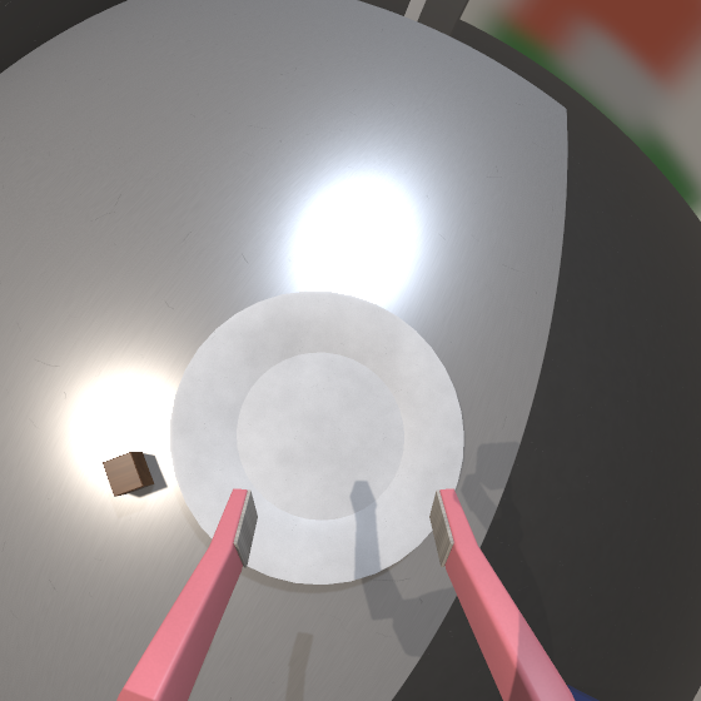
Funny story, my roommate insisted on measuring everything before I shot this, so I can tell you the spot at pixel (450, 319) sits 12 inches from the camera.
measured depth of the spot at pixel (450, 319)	12 inches
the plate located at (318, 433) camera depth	10 inches
